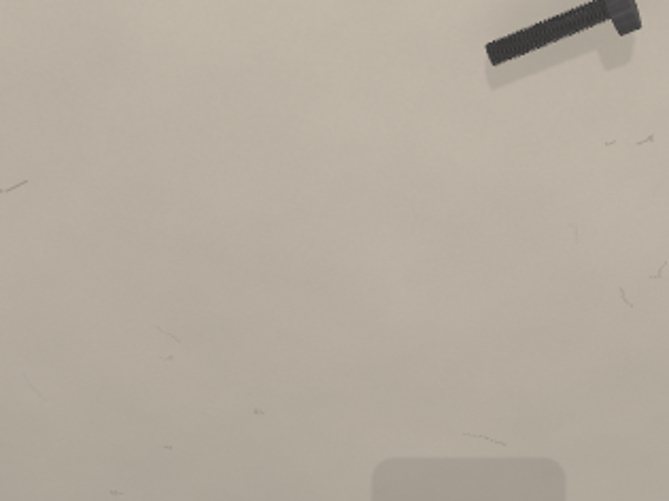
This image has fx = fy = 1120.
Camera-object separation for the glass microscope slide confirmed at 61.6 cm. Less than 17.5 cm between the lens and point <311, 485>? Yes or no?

no

